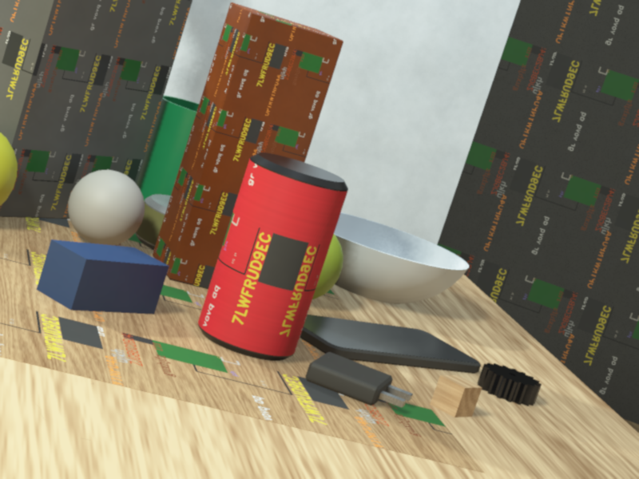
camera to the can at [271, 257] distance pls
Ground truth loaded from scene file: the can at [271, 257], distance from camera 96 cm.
96 cm
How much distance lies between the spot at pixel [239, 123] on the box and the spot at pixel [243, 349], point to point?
About 19.9 cm
